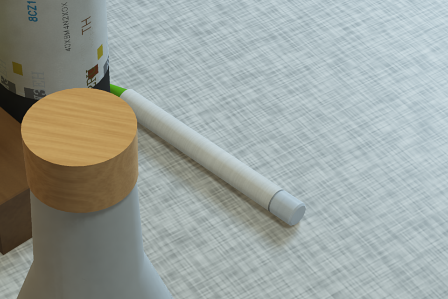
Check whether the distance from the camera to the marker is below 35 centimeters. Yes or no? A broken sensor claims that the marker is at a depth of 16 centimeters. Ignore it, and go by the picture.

no

